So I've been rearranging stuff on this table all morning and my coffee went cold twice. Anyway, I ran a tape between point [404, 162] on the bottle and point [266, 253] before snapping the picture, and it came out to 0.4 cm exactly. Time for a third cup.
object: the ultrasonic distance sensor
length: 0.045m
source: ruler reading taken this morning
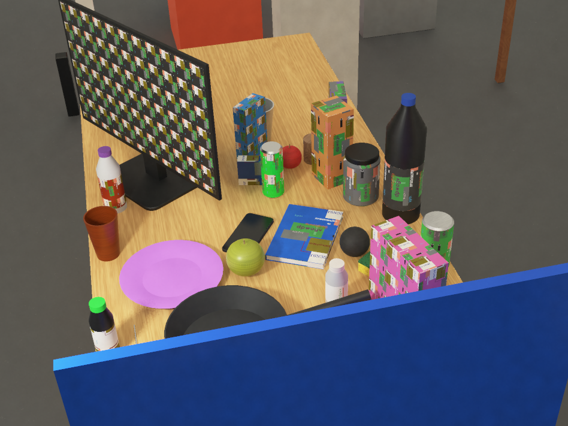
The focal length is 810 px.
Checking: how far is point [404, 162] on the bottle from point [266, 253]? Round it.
0.4 cm can't be right. It looks like about 0.4m.
